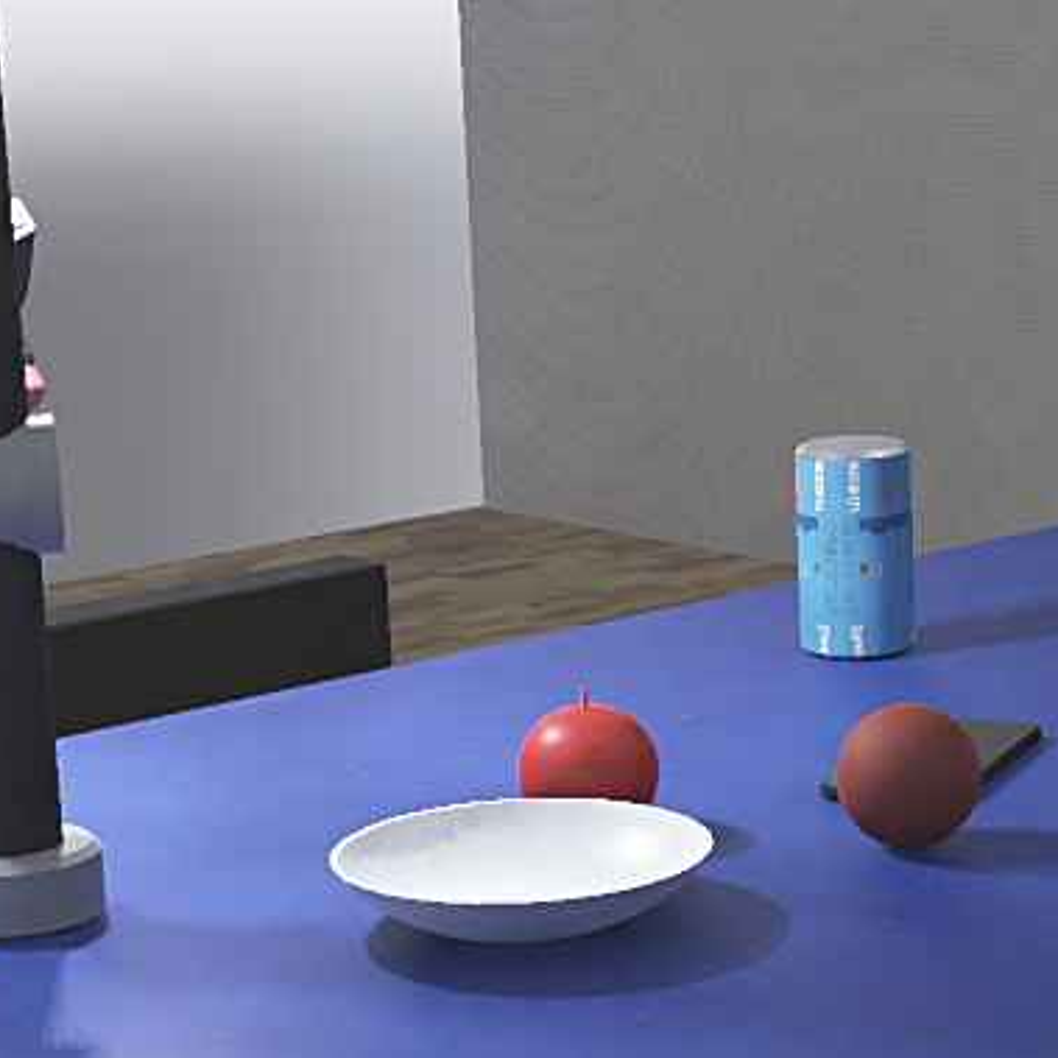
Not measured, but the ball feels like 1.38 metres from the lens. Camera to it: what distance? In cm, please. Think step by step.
Real size ≈ 6.3 cm
Opposite edges: (838, 776), (978, 776)
Apparent size = 978 − 838 = 140 px
Focal length ≈ 3430 px
Distance = focal length × real size ÷ apparent size = 3430 × 6.3 ÷ 140 = 154.3 cm
